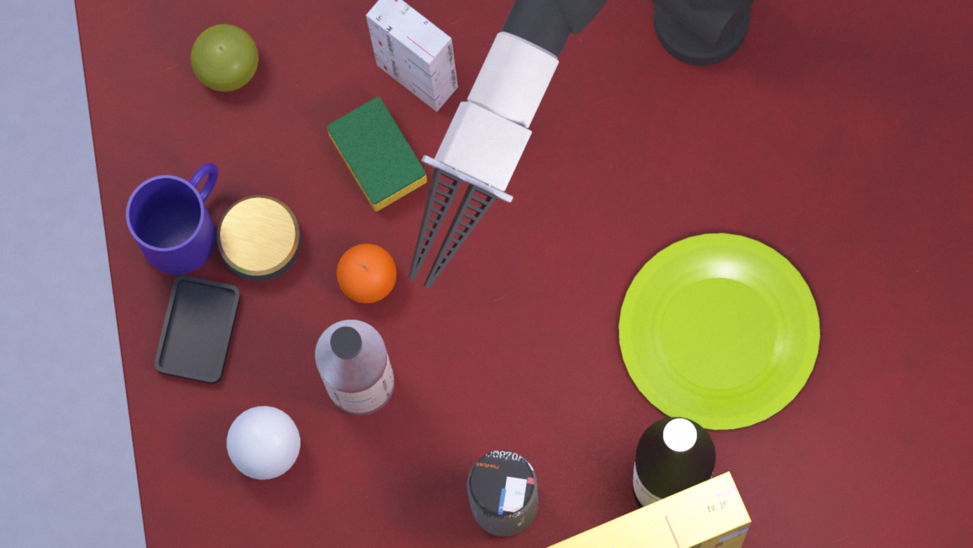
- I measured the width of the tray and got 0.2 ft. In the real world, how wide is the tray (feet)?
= 0.2
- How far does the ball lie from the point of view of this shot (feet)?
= 8.4
